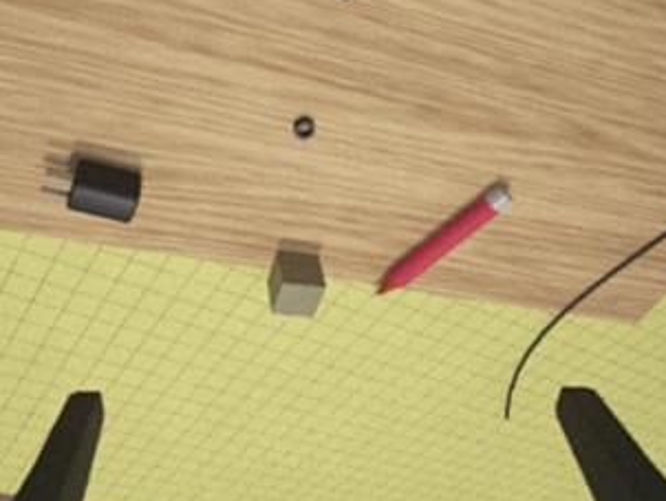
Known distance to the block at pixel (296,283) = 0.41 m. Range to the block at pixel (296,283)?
0.41 m
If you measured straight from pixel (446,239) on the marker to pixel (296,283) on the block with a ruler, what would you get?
0.113 m
